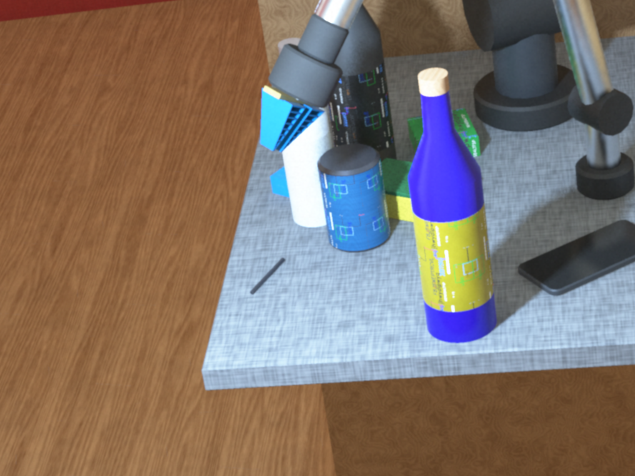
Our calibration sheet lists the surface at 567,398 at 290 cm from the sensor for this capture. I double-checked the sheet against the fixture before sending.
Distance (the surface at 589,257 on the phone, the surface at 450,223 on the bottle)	24 cm
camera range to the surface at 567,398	290 cm
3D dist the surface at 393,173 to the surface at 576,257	28 cm
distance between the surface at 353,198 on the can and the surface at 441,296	22 cm
